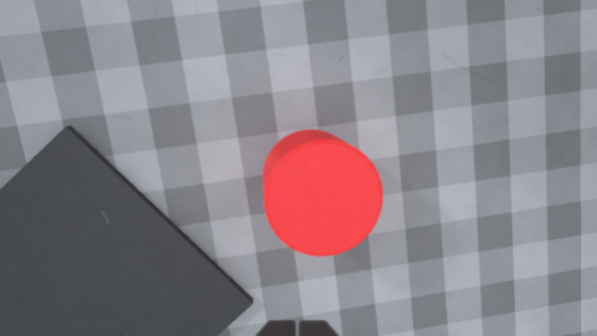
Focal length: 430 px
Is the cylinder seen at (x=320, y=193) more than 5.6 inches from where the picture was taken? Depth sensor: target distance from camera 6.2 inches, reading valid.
yes
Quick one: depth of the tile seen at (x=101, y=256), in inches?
7.6 inches
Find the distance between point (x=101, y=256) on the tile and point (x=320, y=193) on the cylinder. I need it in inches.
4.3 inches
